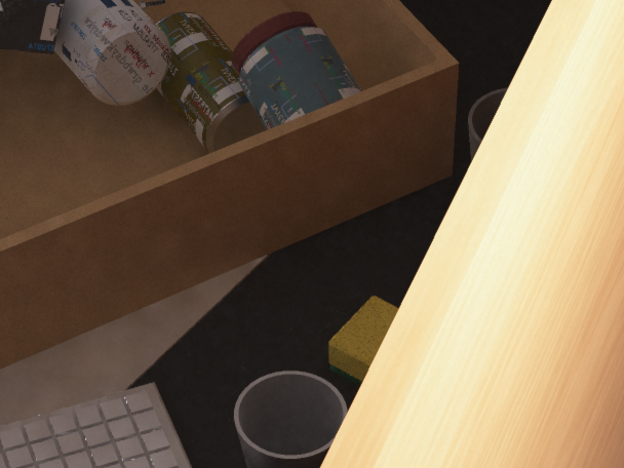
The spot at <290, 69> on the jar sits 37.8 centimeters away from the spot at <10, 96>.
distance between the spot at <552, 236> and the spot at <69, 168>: 101.4 centimeters
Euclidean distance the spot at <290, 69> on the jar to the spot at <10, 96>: 37.8 centimeters
